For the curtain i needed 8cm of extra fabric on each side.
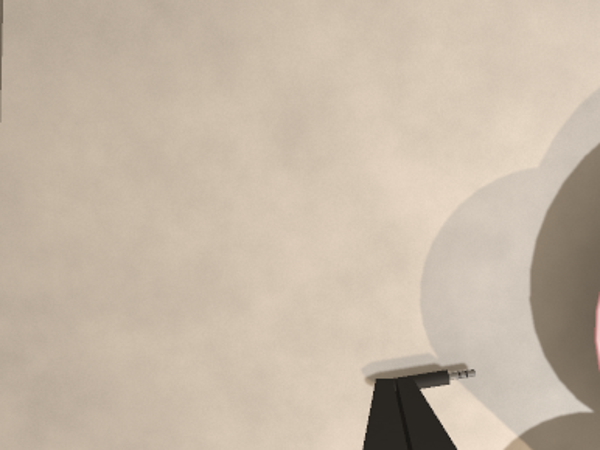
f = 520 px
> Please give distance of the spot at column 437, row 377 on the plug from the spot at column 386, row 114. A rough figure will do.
13cm
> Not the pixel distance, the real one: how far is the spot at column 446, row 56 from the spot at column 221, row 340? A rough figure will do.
18cm
